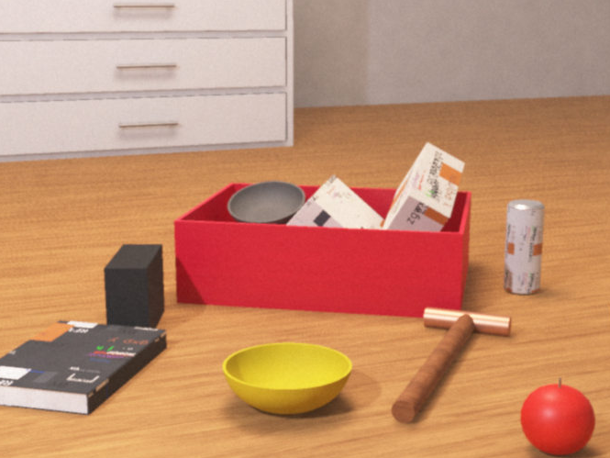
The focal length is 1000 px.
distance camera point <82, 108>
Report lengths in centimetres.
267
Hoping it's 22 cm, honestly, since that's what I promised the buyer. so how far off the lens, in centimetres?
267
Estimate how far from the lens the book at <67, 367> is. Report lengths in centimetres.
110.6
